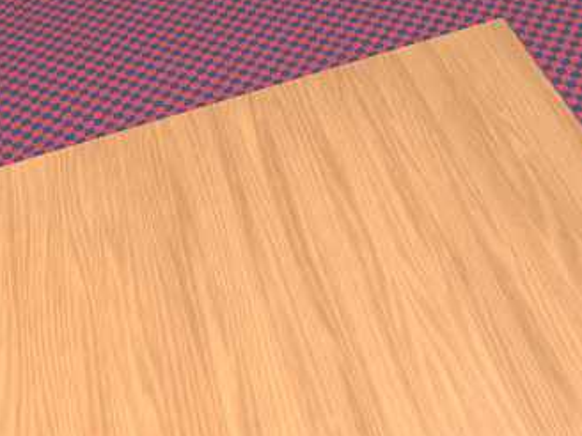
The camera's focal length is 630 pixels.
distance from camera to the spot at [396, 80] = 60 cm
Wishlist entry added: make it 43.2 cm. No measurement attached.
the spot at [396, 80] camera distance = 60 cm
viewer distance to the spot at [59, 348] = 49.3 cm
